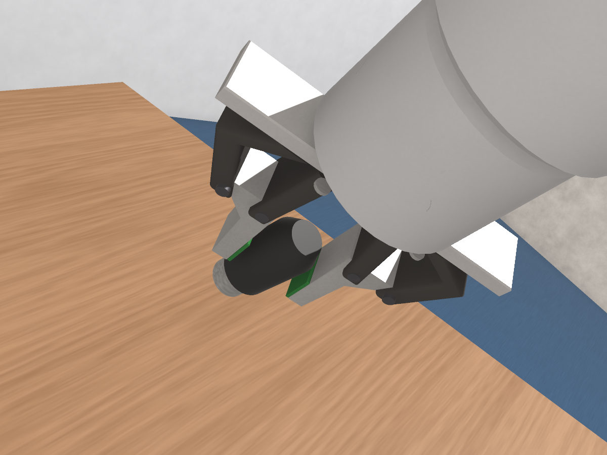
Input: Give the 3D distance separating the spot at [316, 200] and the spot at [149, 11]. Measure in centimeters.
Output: ~79.6 cm
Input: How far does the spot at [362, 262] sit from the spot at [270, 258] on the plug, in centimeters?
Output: ~3.5 cm
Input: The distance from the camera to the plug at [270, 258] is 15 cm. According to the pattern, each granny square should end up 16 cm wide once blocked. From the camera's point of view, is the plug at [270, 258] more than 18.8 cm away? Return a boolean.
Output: false
